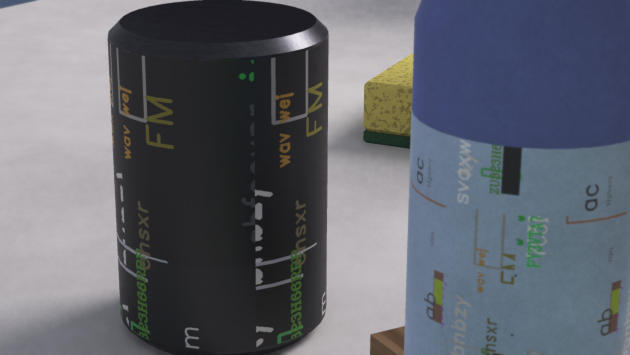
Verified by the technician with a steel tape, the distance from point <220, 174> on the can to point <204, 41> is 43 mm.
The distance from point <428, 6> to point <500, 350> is 84 mm.
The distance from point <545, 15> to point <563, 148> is 31 mm.
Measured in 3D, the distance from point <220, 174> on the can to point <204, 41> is 43 mm.
